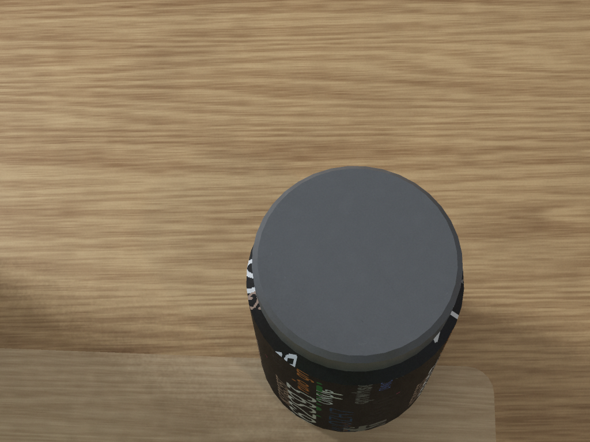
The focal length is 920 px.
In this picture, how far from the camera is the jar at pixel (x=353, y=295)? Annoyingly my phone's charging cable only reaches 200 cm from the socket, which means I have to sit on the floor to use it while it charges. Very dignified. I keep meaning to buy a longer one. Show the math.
True size ≈ 7.4 cm
Edges: (248, 264), (452, 331)
Apparent size = √((452 − 248)² + (331 − 264)²) = 215 px
Depth = focal length × true size ÷ apparent size = 920 × 7.4 ÷ 215 = 31.7 cm
